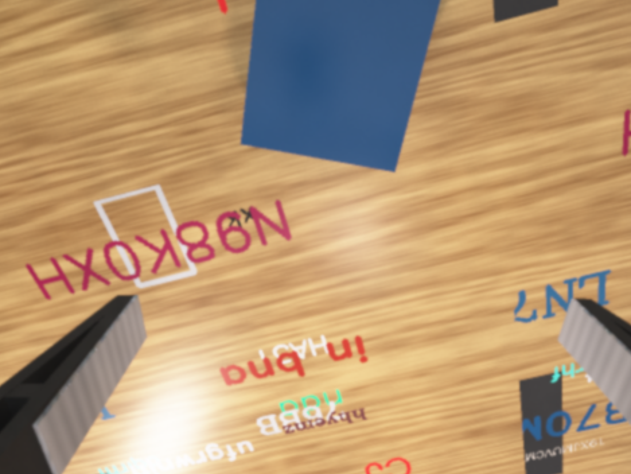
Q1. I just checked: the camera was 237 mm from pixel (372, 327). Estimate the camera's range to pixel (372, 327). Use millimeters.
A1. 237 mm

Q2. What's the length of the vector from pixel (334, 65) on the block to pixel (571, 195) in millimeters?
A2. 161 mm

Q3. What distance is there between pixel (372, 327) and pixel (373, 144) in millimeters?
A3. 137 mm

